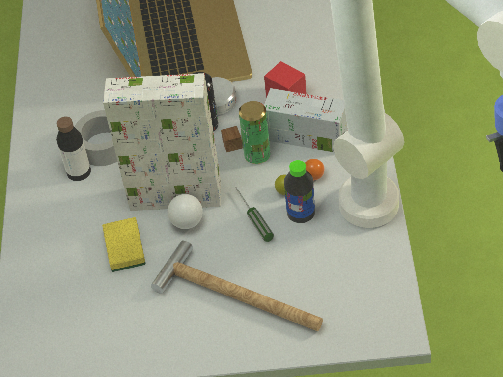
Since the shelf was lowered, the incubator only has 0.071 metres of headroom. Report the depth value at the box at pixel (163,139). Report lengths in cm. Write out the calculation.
Actual span: about 18.4 cm
Endpoints: (114, 149), (213, 134)
Span in pixels = sqrt((213 - 114)^2 + (149 - 134)^2) = 100 px
Focal length: about 1190 px
Depth = focal length * actual span / span in pixels = 1190 * 18.4 / 100 = 219.0 cm
